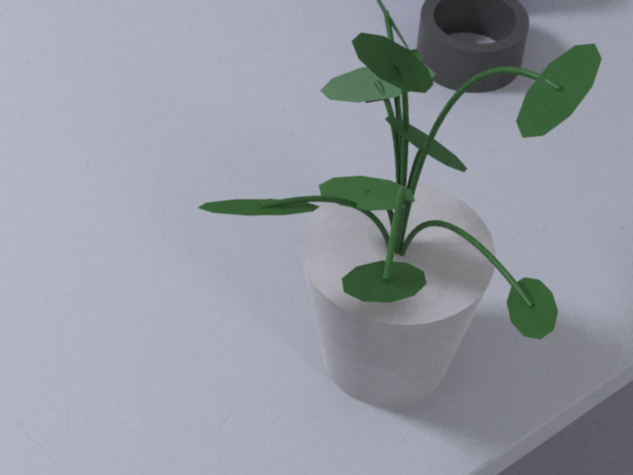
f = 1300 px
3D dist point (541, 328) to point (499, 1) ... 57.4 centimetres
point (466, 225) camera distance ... 91.5 centimetres
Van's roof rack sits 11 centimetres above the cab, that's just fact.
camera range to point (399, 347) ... 88 centimetres
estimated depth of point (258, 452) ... 92.6 centimetres
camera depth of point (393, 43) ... 78.6 centimetres
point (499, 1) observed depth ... 121.4 centimetres
